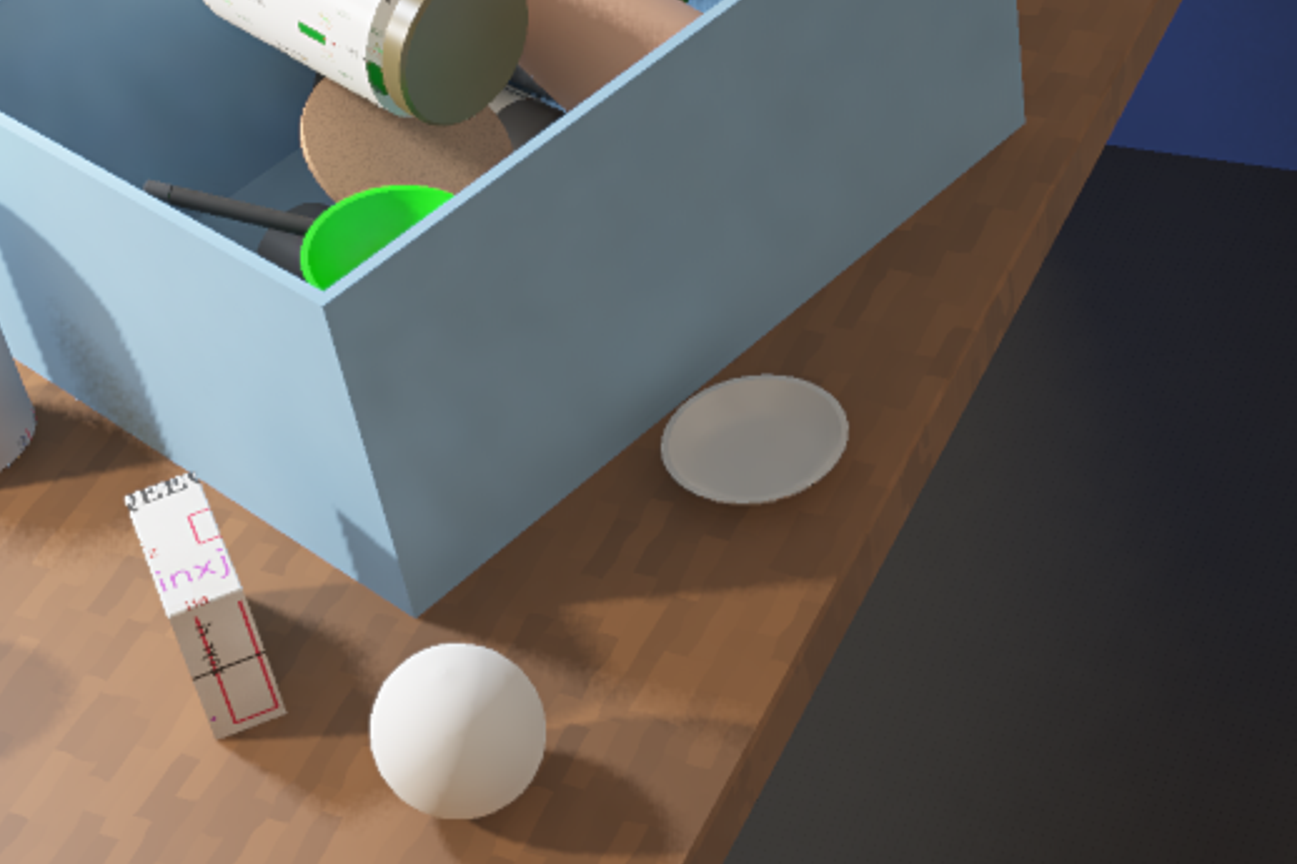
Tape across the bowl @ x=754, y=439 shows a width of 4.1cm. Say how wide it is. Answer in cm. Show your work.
Real span ≈ 4.1 cm (given)
Answer: 4.1 cm
